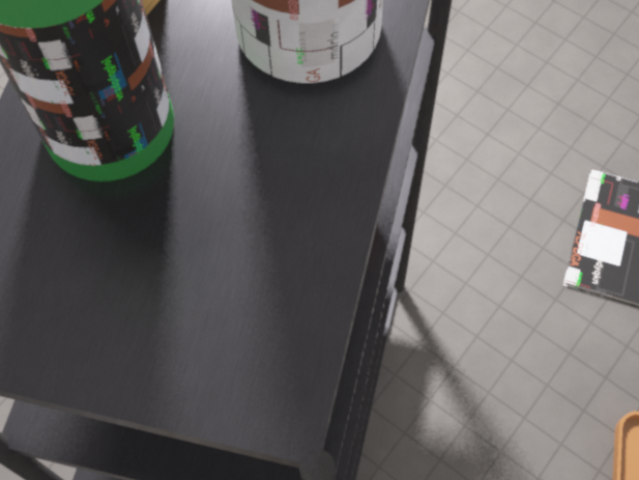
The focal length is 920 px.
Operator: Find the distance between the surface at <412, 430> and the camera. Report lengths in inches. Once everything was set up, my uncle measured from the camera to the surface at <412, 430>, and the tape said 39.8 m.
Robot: I think there's been a mix-up: it looks like 39.8 in, not 39.8 m.
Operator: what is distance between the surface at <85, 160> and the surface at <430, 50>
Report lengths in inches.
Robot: 12.4 in
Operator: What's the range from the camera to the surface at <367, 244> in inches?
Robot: 16.4 in
